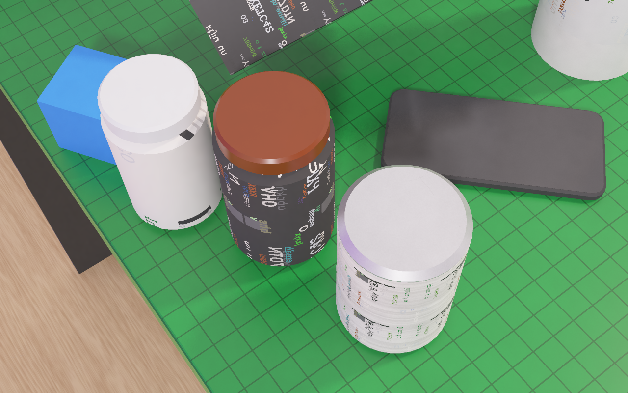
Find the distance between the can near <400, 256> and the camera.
Roughly 16.8 inches
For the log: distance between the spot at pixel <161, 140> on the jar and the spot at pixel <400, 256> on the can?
Roughly 6.2 inches
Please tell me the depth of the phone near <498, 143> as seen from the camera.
Roughly 23.2 inches
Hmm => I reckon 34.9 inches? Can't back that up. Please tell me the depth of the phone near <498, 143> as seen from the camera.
Roughly 23.2 inches
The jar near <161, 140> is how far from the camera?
Roughly 18.8 inches
